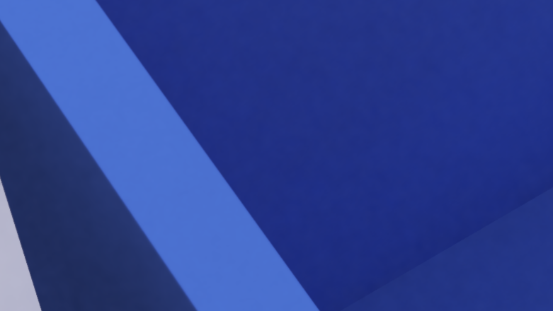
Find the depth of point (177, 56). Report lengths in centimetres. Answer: 29.1 cm
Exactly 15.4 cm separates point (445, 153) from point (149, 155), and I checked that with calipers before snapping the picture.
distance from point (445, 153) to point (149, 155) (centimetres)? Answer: 15.4 cm
